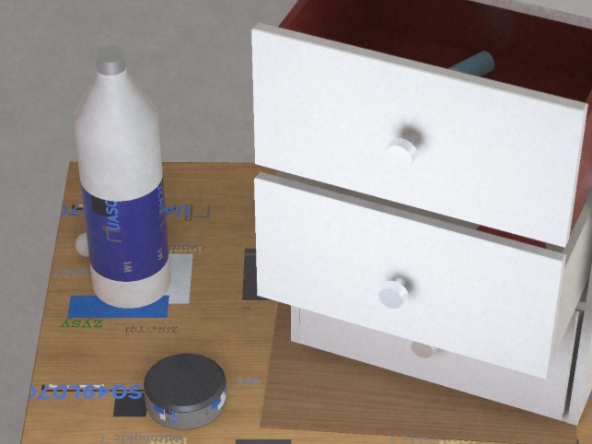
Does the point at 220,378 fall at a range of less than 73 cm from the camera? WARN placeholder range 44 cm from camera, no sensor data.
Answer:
No
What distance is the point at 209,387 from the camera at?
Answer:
Around 172 cm
